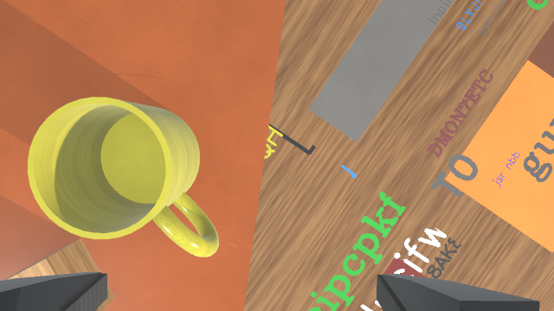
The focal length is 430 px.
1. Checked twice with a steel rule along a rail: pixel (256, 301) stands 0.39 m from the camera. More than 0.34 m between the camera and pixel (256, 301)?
Yes
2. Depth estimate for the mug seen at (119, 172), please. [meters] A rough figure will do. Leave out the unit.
0.37
